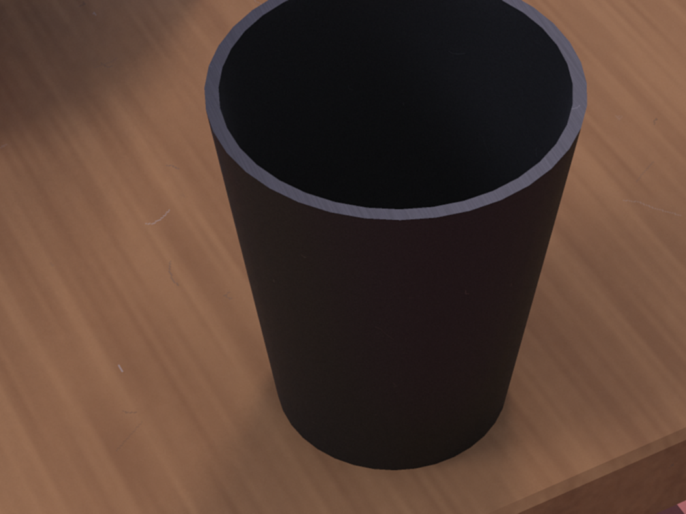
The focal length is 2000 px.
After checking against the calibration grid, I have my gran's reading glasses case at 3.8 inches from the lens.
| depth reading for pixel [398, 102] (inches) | 18.6 |
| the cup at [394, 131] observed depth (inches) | 18.8 |
